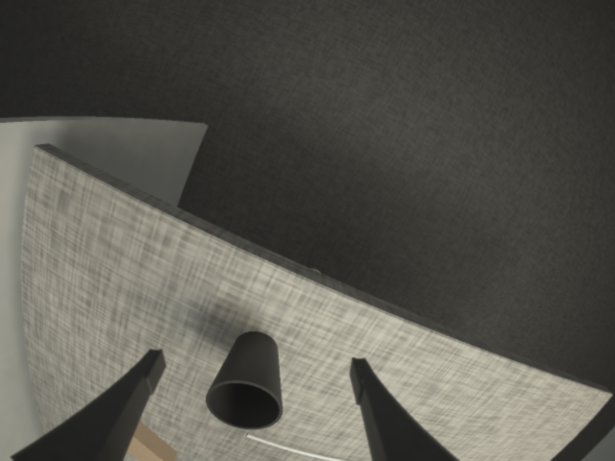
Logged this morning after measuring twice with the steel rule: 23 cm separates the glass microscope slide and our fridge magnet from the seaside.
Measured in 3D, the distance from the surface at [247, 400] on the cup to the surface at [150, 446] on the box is 24.2 cm.
